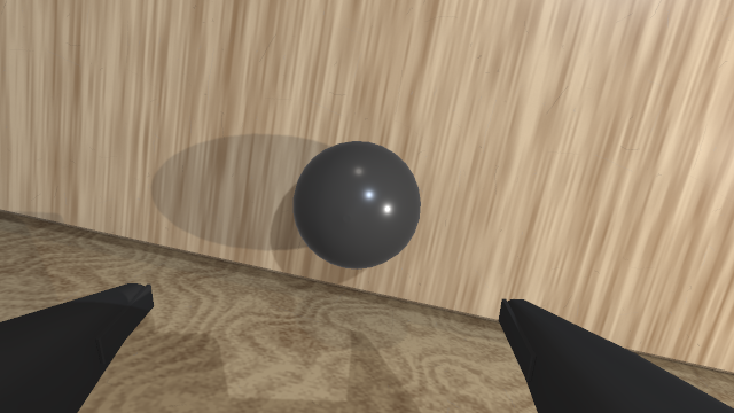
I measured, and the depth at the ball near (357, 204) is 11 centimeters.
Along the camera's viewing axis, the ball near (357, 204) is 11 centimeters out.
